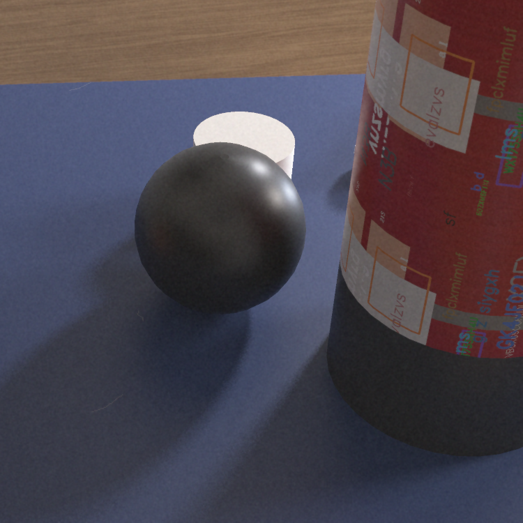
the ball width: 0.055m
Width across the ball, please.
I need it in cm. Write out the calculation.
Physical size = 5.5 cm (from the question)
Answer: 5.5 cm
